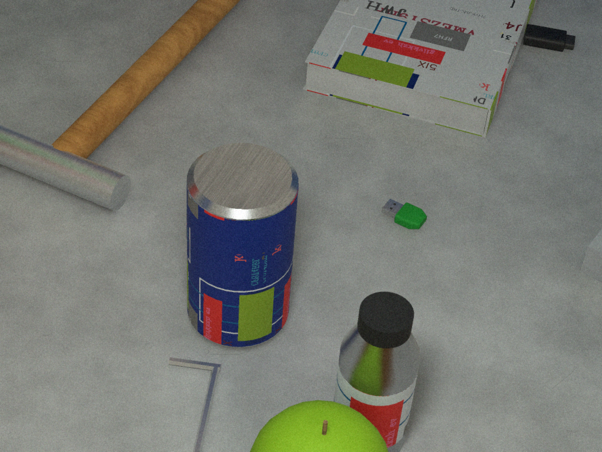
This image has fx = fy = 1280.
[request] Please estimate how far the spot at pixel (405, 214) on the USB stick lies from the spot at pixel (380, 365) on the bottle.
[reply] 22 centimetres.
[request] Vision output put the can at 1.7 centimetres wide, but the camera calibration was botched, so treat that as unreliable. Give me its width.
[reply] 6.4 centimetres.
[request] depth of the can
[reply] 74.8 centimetres.
